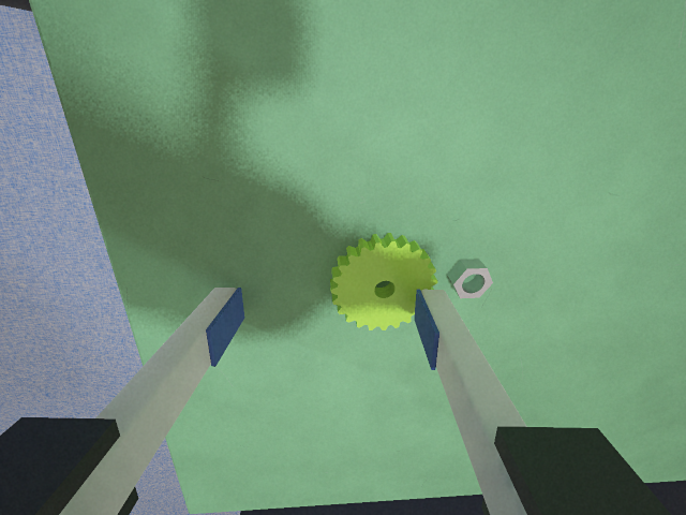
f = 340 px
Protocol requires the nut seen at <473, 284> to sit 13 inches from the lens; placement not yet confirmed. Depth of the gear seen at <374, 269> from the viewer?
5.6 inches

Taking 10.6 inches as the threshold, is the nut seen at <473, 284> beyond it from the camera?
no

